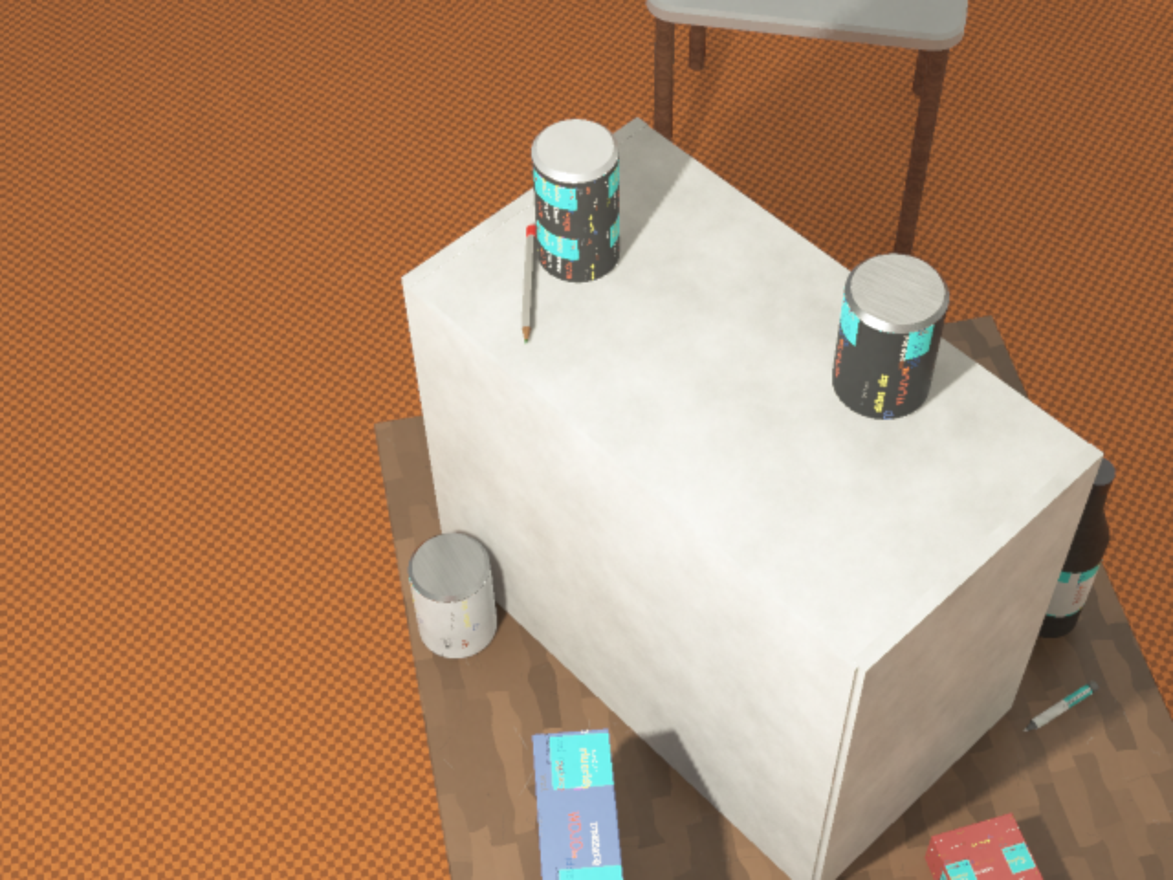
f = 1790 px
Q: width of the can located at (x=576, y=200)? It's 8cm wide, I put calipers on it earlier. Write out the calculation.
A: Real size ≈ 8.0 cm (from the question)
Answer: 8.0 cm
